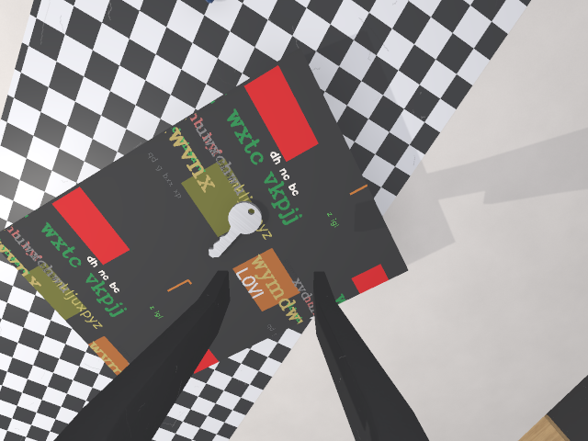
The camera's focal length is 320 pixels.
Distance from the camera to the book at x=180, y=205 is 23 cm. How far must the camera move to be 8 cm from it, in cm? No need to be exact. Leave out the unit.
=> 15
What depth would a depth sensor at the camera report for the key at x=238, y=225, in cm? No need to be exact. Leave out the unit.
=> 23
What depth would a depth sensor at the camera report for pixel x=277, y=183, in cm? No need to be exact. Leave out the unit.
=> 23
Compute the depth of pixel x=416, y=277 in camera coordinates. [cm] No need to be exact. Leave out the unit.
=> 30
